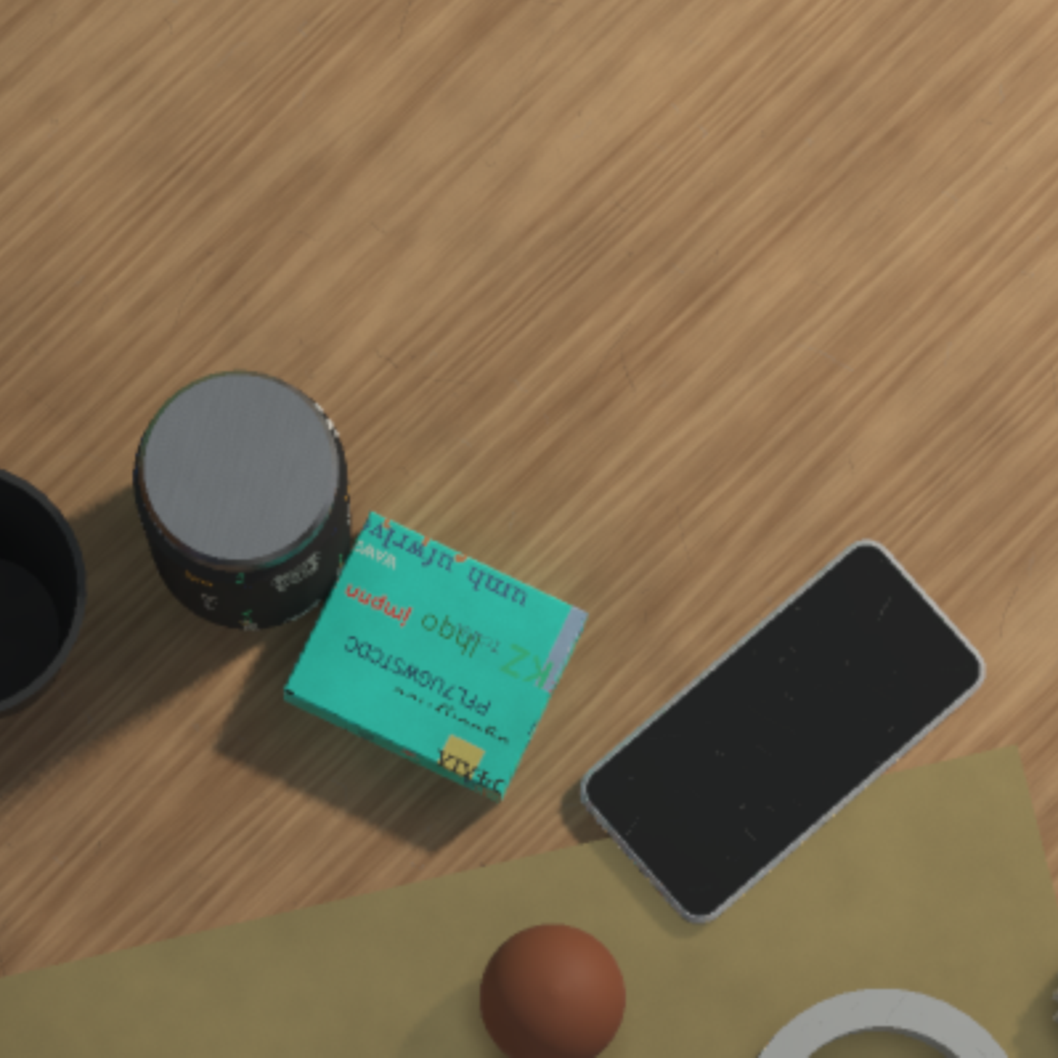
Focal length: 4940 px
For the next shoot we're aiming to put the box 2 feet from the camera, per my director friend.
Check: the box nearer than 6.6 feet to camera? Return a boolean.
true
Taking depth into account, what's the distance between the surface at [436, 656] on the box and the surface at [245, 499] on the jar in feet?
0.4 feet
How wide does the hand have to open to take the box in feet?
0.3 feet
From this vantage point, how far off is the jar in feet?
5.4 feet
